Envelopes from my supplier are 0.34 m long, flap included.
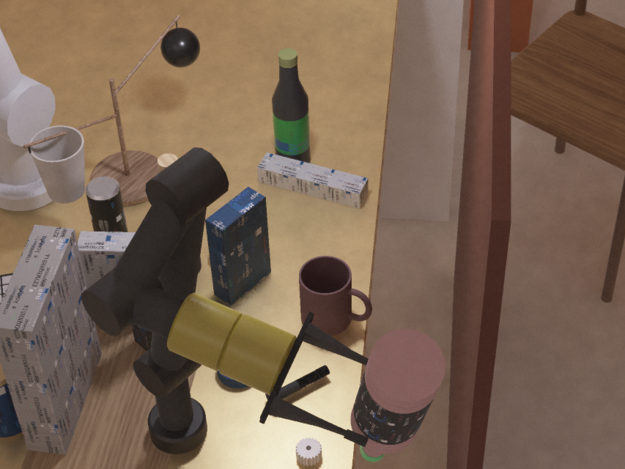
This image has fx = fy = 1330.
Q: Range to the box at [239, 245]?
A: The depth is 1.99 m.
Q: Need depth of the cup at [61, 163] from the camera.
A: It's roughly 2.01 m from the lens.
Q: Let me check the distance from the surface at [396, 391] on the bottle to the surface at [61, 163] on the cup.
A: I'd say 0.88 m.
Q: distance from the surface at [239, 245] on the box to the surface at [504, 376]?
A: They're about 1.27 m apart.
